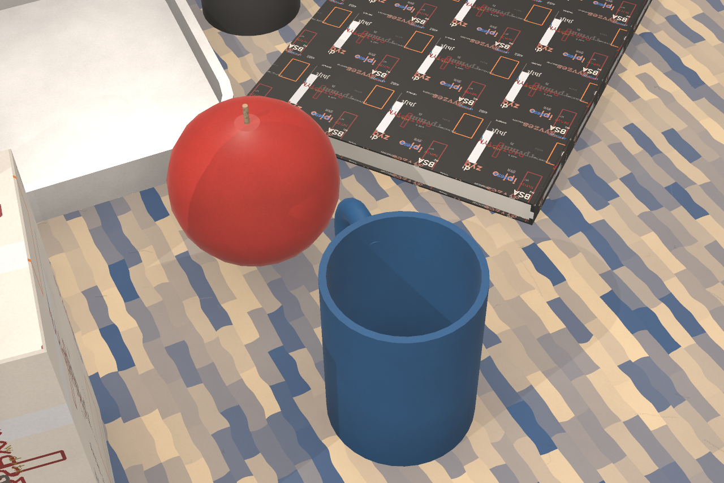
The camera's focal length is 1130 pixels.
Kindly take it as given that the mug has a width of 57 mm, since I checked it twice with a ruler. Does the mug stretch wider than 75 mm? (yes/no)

No

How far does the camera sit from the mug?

Depth: 444 mm.

